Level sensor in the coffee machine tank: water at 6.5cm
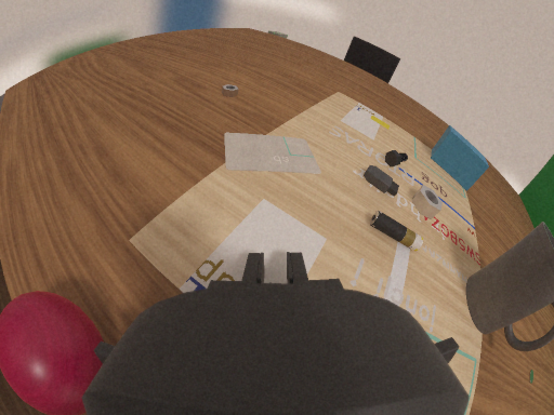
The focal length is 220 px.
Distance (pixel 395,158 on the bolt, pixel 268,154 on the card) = 15.4cm
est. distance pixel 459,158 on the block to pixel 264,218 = 35.2cm
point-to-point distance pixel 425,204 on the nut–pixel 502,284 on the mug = 11.7cm
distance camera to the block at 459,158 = 27.9cm
